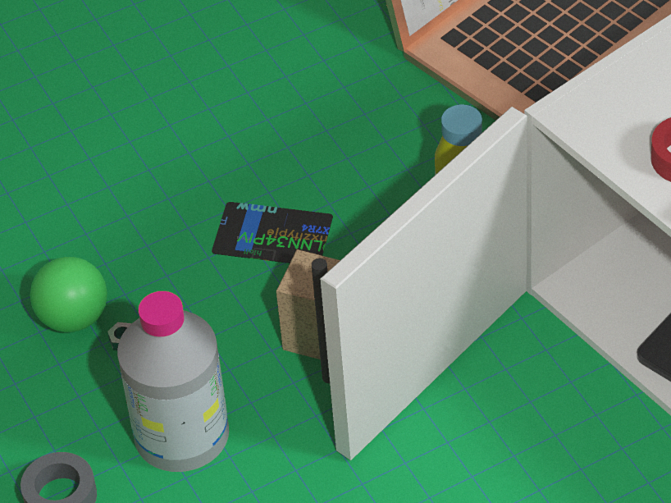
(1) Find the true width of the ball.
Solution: about 0.06 meters
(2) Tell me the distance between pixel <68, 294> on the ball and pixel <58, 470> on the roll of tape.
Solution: about 0.14 meters
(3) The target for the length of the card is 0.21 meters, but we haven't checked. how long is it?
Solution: about 0.08 meters
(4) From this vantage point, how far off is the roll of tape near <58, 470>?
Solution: about 1.81 meters
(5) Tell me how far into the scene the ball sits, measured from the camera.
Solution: about 1.87 meters
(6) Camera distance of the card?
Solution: about 1.98 meters
